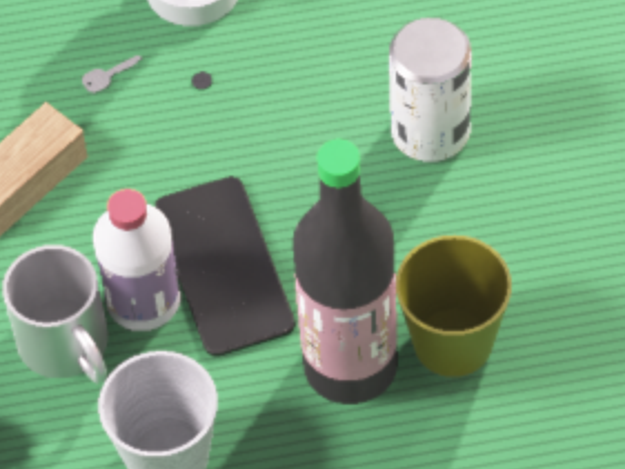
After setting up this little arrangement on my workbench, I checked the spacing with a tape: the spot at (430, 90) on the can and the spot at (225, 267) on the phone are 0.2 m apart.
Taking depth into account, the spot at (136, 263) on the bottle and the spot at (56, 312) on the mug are 0.1 m apart.
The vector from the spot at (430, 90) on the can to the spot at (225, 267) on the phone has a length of 0.2 m.
